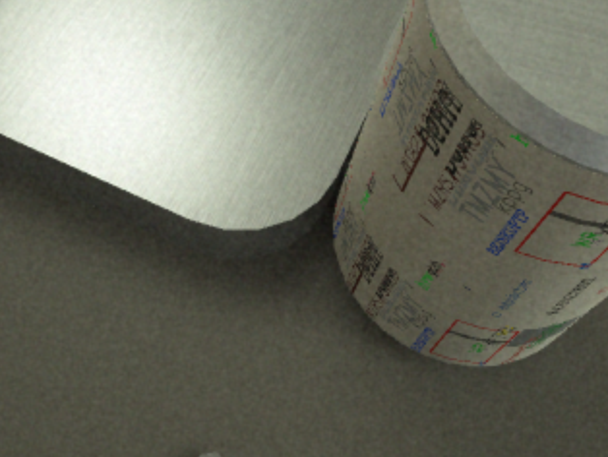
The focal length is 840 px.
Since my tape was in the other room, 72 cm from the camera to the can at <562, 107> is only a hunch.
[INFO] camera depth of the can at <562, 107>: 13.4 cm.
